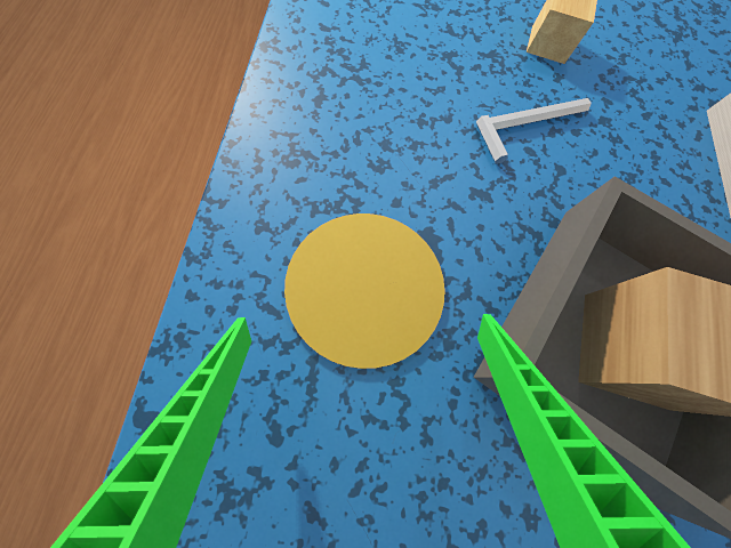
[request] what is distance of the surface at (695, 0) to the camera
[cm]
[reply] 27.8
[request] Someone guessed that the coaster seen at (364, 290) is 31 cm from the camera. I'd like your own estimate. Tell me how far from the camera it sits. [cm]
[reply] 17.5
